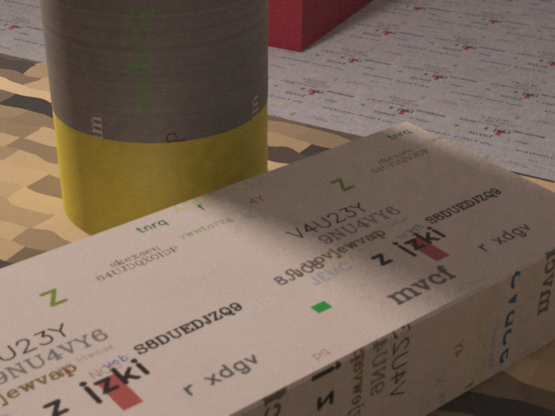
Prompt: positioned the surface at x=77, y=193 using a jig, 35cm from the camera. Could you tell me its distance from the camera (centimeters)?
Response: 35

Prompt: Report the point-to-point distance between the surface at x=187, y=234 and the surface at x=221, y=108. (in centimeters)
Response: 5.8

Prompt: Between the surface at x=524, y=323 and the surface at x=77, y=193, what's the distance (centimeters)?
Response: 15.6

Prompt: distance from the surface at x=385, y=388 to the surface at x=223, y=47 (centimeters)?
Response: 12.3

